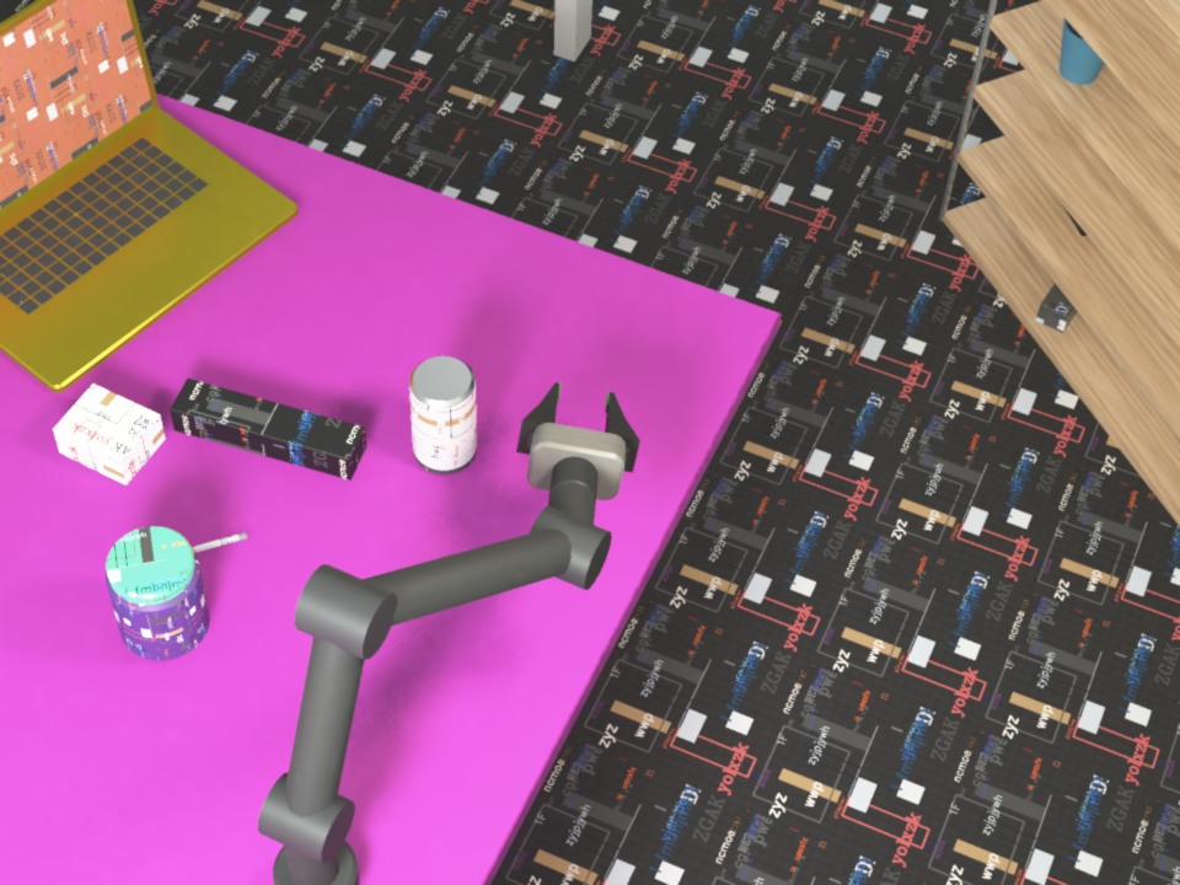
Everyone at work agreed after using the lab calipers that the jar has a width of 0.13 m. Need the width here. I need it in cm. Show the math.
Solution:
Physical span: about 13.0 cm (your figure)
So the width is 13.0 cm.
